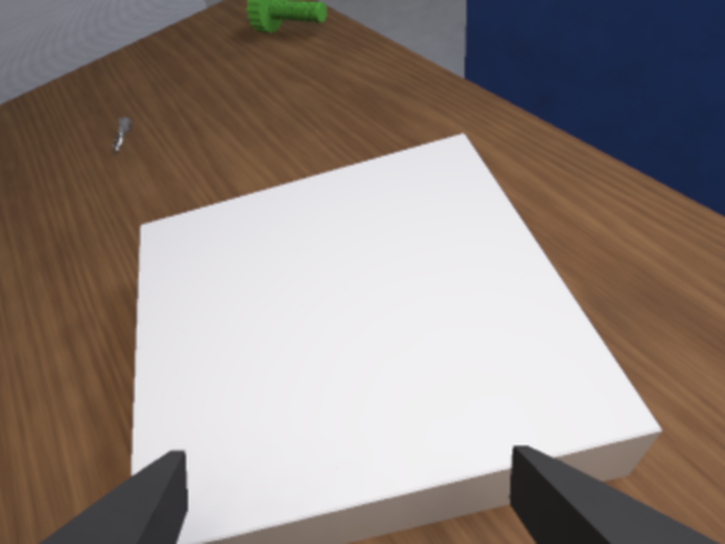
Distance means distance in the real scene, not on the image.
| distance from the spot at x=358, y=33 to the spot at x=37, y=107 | 12.1 in. |
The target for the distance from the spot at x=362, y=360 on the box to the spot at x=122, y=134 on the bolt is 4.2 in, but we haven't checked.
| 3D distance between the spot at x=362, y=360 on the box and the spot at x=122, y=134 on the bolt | 12.3 in. |
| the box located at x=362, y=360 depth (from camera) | 8.2 in. |
